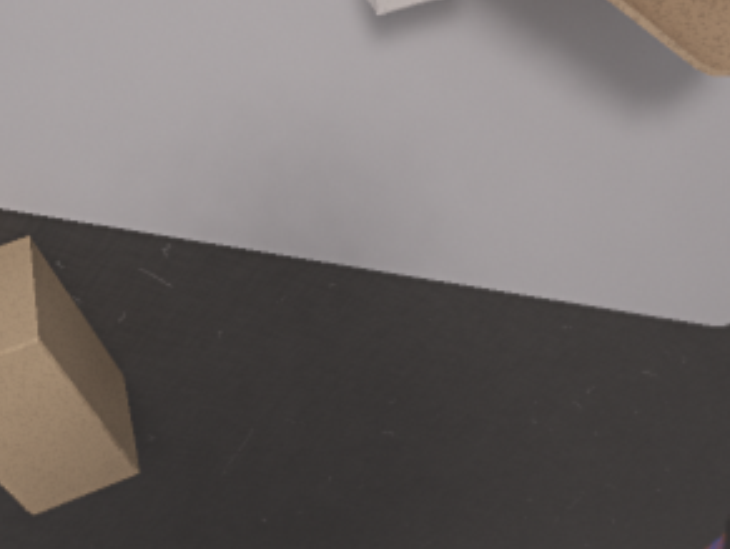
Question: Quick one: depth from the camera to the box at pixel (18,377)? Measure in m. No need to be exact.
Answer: 0.26 m

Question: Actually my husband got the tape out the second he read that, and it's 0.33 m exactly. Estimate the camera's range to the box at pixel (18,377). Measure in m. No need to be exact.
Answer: 0.33 m

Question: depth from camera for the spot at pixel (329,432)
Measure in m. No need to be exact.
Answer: 0.53 m

